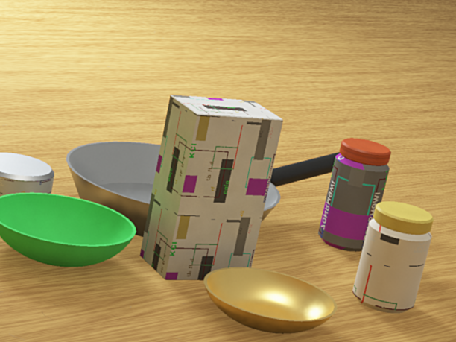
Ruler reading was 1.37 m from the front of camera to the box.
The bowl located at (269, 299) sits 1.37 m from the camera.
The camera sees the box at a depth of 1.37 m.
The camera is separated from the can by 1.49 m.
